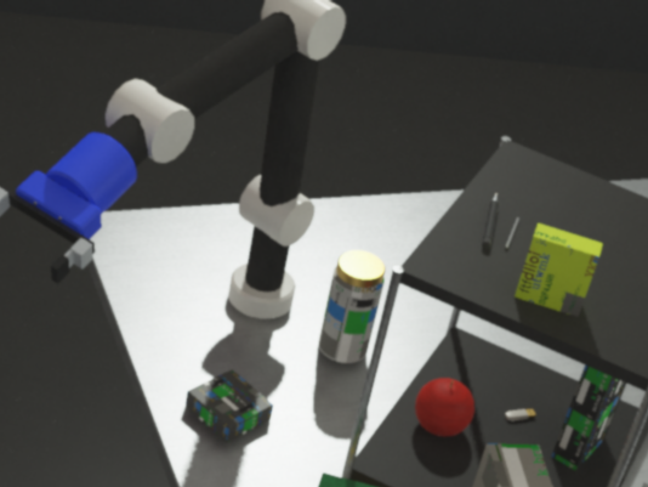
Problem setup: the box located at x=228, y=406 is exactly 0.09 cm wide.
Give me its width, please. That 0.09 cm doesn't fit this picture. I'd estimate 0.09m.
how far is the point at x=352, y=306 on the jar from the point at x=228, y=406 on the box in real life Looks like 0.22m.
